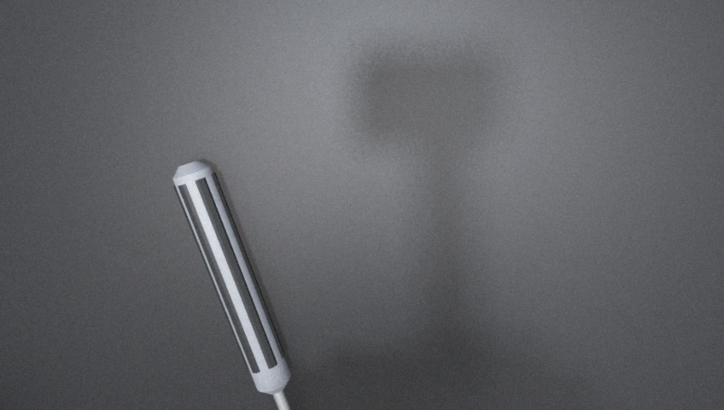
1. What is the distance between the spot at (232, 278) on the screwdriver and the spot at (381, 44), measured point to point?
0.08 metres
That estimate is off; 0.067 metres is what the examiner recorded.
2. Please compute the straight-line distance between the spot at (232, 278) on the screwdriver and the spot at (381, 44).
0.067 metres
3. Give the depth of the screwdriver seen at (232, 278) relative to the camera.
0.135 metres
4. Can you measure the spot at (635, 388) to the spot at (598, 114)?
0.075 metres
